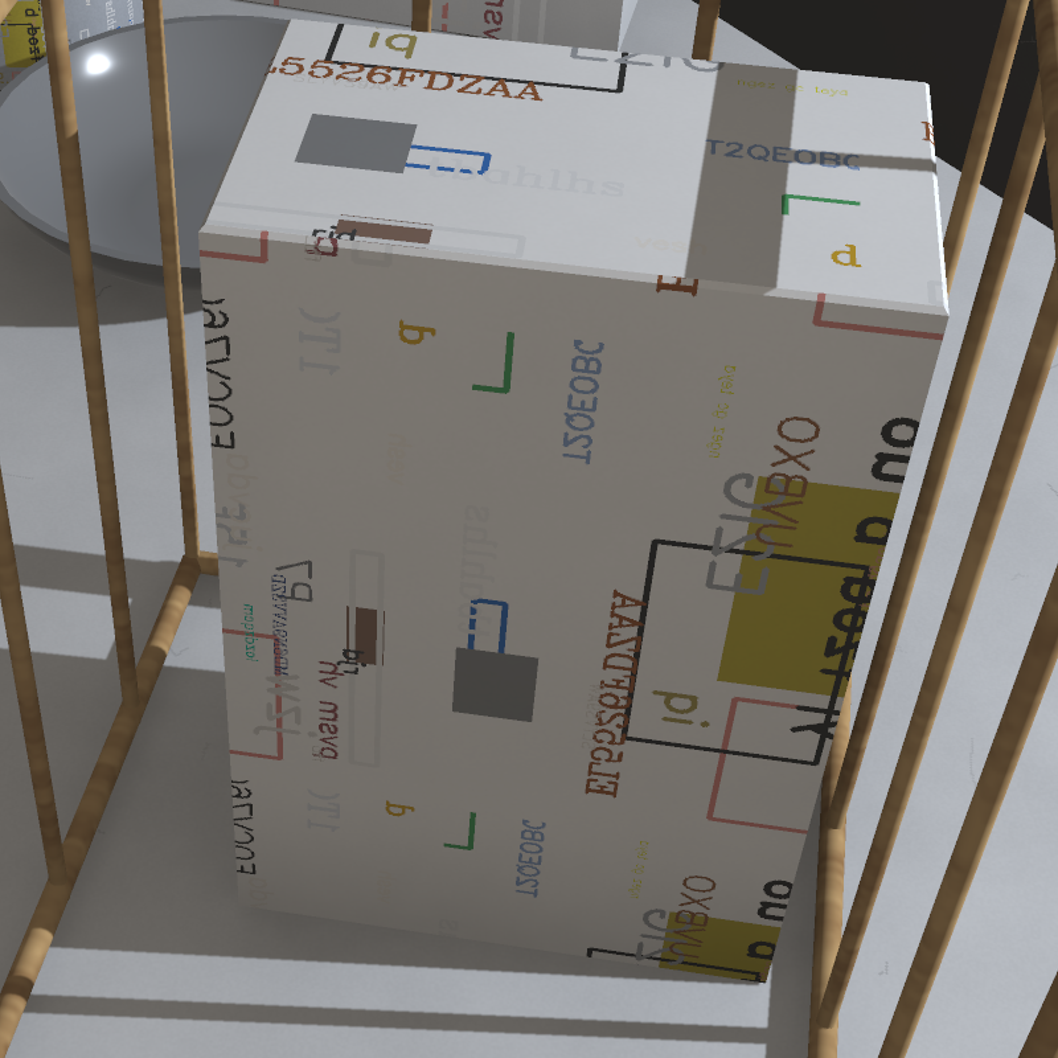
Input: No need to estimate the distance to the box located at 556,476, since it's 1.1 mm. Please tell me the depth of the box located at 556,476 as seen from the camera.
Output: It looks closer to 273 mm, so I'd double-check that 1.1 mm.
